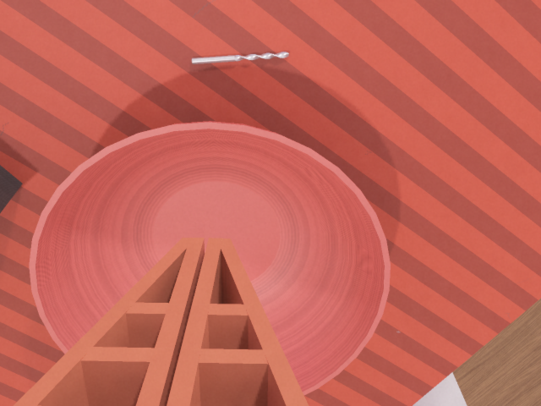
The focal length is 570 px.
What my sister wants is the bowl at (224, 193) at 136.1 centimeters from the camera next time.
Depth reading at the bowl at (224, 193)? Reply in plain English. Depth: 31.9 centimeters.
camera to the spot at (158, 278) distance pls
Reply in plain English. Close to 9.6 centimeters.
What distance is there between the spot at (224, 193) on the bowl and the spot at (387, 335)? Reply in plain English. approx 15.2 centimeters
